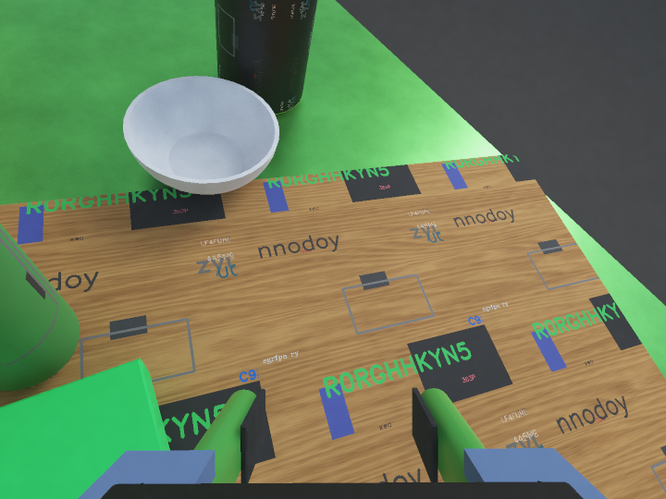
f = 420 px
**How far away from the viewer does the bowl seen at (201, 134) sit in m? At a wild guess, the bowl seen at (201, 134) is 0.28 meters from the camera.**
0.33 meters.

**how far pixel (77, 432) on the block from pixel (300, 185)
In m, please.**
0.21 meters.

